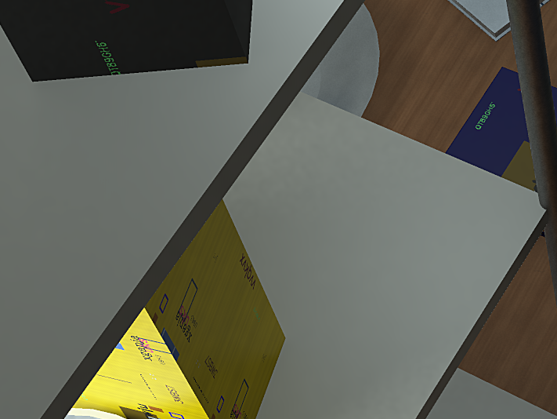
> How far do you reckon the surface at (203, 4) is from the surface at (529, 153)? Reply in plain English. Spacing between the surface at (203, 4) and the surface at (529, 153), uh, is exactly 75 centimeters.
In the real scene, the surface at (203, 4) and the surface at (529, 153) are separated by 75 centimeters, point to point.
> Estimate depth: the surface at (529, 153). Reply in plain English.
The range from the camera to the surface at (529, 153) is 134.9 centimeters.
